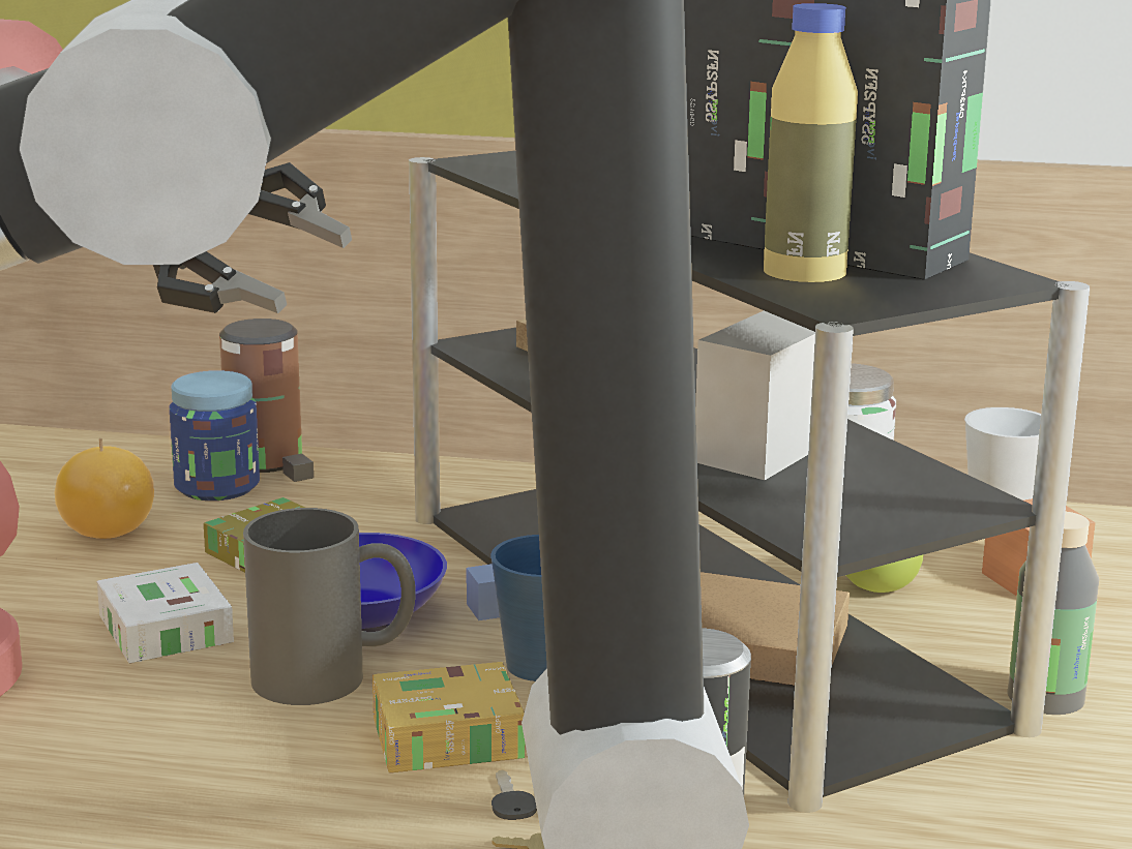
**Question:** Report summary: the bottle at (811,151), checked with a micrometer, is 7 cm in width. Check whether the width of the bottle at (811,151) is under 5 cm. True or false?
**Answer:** False.

